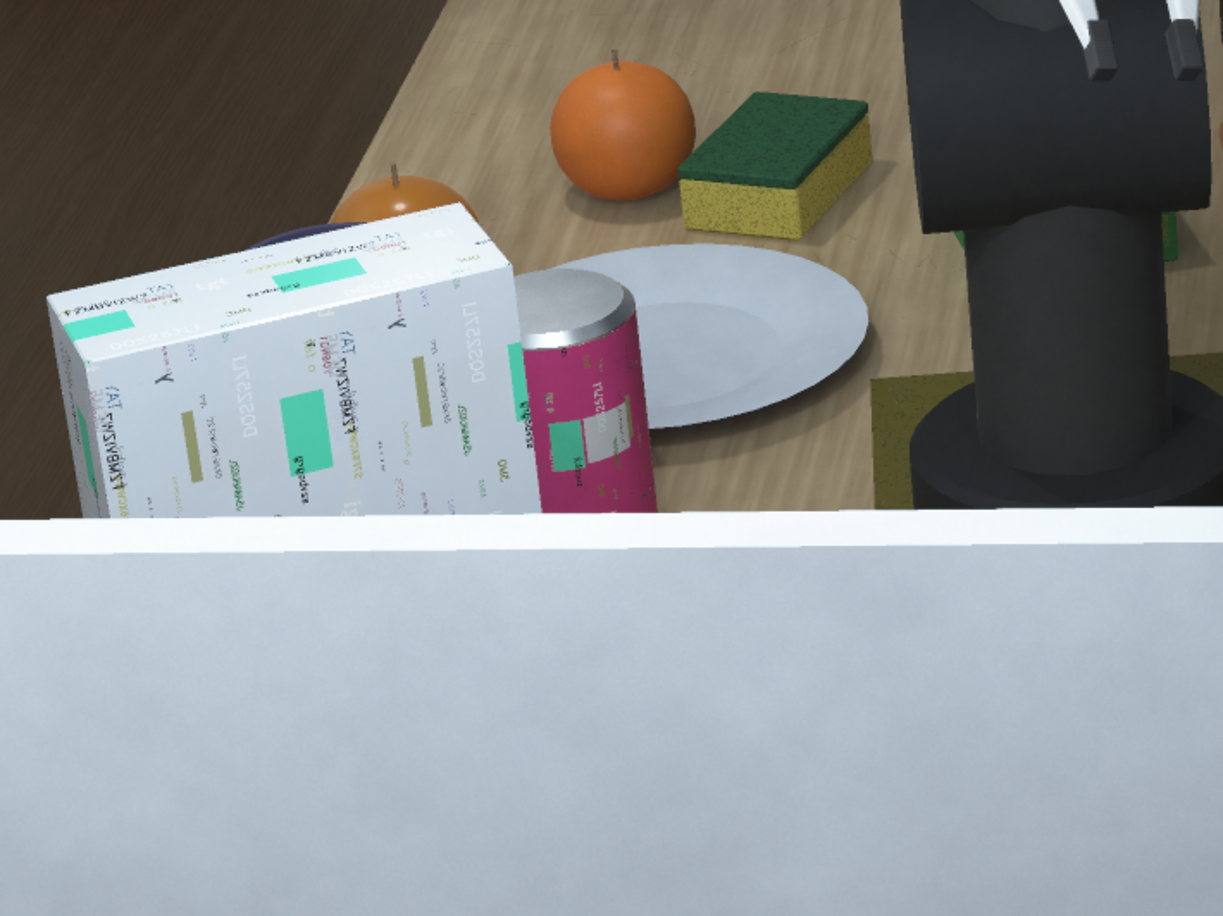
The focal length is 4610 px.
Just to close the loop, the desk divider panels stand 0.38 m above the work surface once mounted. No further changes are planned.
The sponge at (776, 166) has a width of 0.08 m.
